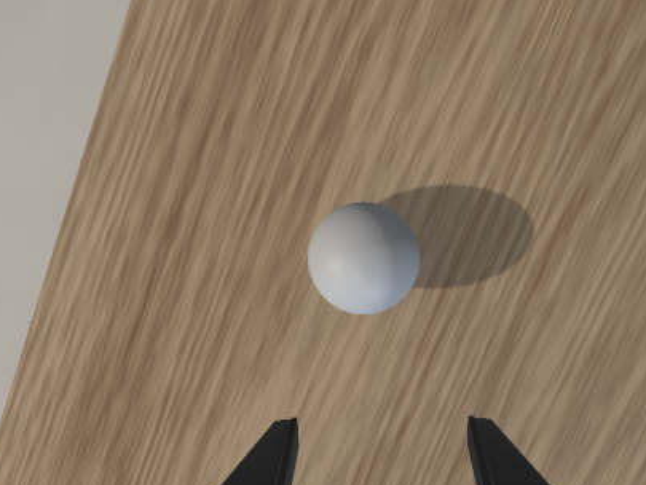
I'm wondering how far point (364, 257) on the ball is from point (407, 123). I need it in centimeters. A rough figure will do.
6
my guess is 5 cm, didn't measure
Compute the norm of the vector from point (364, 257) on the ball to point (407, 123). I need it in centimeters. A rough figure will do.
6
